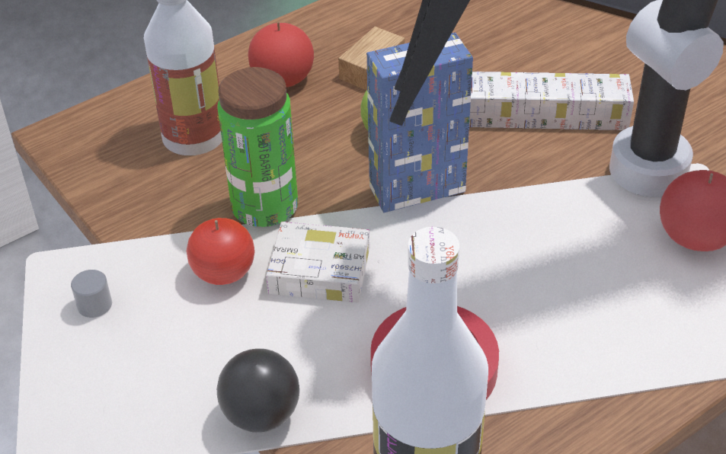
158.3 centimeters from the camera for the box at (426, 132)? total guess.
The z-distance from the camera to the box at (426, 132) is 107.4 centimeters.
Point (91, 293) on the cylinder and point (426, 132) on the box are 33.4 centimeters apart.
